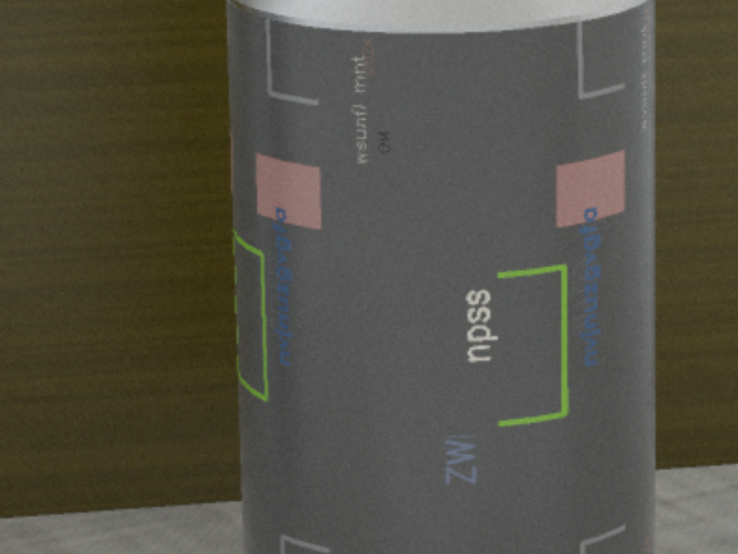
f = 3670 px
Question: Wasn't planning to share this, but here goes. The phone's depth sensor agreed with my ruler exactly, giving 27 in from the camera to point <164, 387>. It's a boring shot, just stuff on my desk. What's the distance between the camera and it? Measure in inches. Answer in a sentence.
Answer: The depth of point <164, 387> is 27 in.

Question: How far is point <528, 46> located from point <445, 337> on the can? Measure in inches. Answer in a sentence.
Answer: Measured point to point, point <445, 337> on the can and point <528, 46> are 2 in apart.

